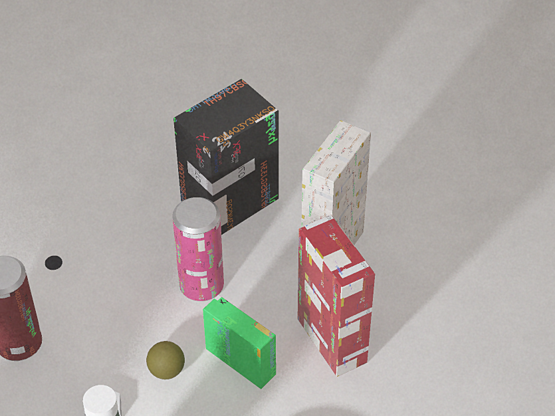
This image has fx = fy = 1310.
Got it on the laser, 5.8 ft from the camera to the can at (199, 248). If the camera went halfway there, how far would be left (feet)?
2.9 ft
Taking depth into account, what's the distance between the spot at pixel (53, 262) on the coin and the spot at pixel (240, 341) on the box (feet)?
roughly 1.1 ft
